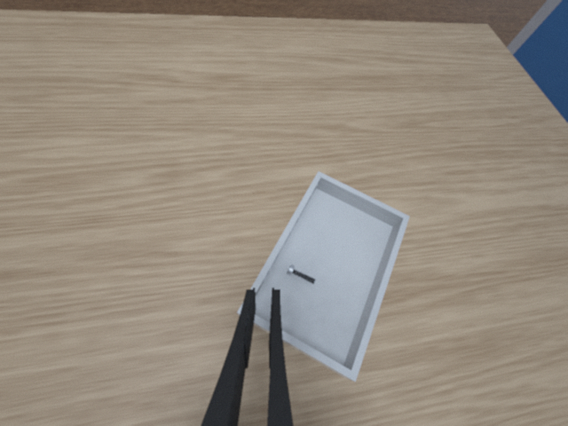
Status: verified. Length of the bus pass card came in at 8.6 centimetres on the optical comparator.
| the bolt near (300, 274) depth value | 22.4 centimetres |
